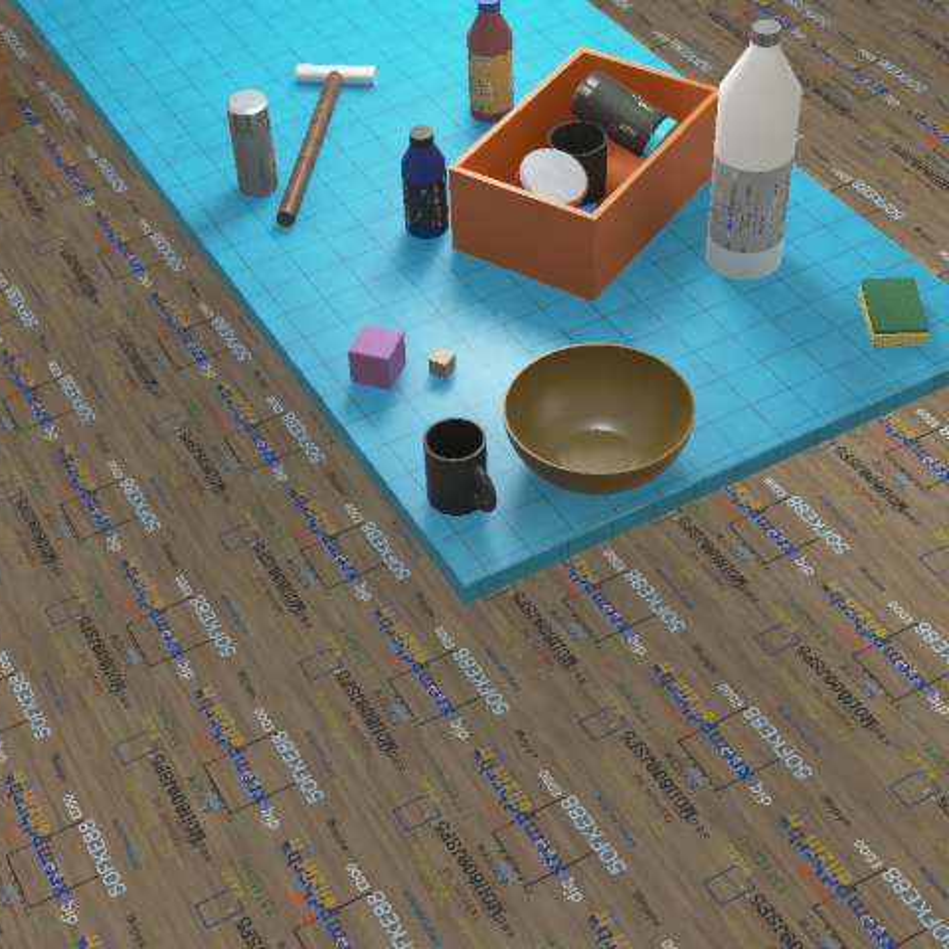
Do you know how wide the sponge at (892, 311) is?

roughly 0.06 m

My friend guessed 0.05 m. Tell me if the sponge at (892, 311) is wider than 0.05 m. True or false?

true

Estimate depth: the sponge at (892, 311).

Approximately 1.93 m.

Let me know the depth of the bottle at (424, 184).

The camera is 2.08 m from the bottle at (424, 184).

